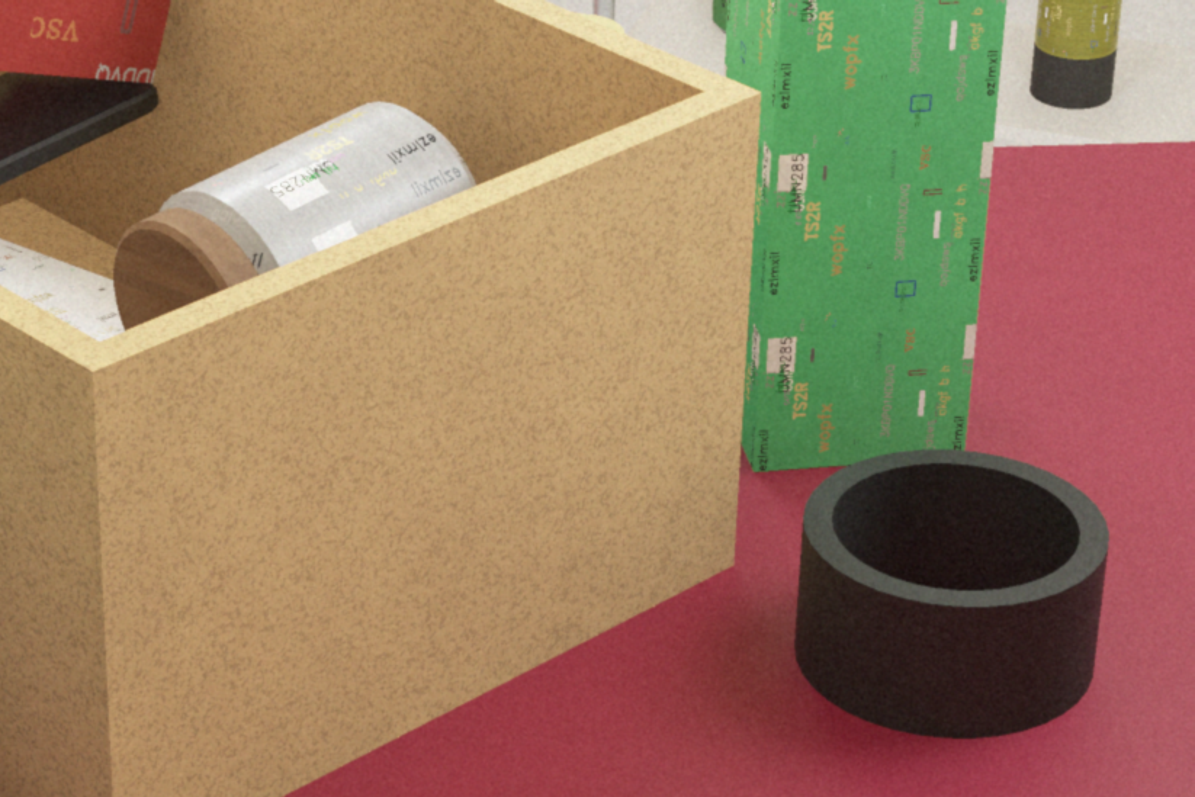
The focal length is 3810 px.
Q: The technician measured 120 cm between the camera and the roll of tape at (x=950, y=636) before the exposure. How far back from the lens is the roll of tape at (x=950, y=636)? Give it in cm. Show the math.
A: Depth = 120.0 cm, as given
There's nothing to calculate: the depth is 120.0 cm.
